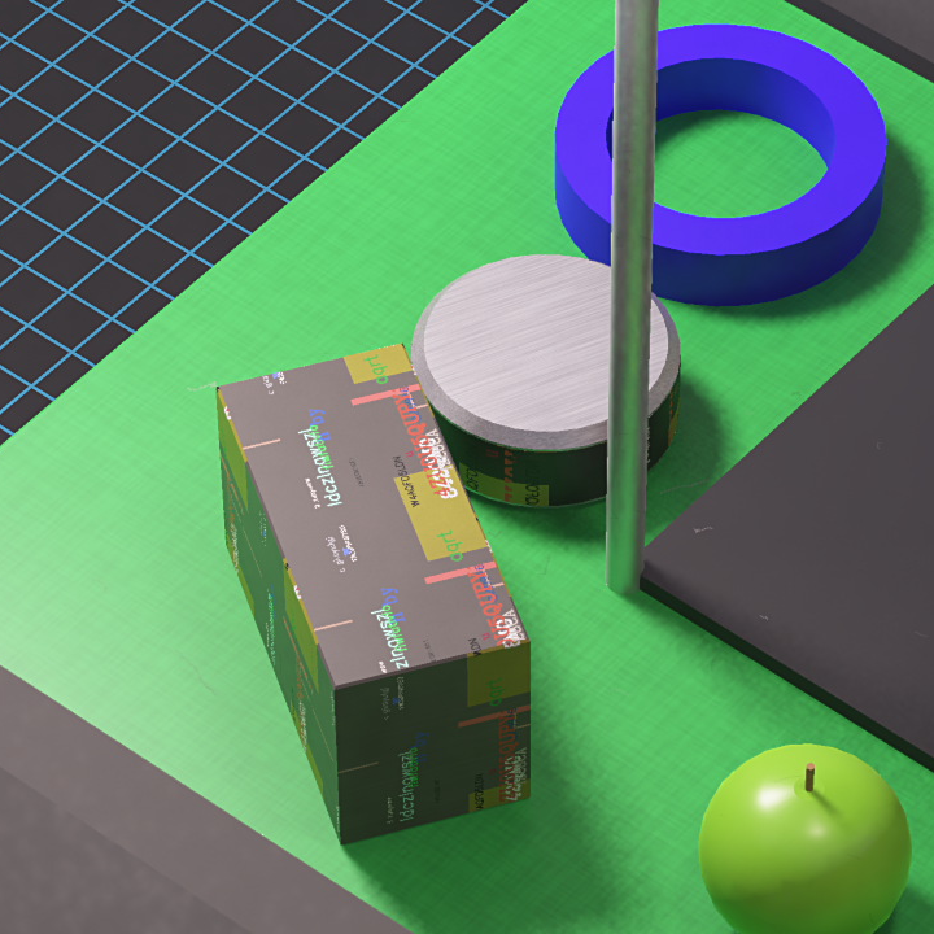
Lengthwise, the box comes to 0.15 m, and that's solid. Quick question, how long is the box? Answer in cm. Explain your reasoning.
Physical span ≈ 15.0 cm, as given
So the length is 15.0 cm.
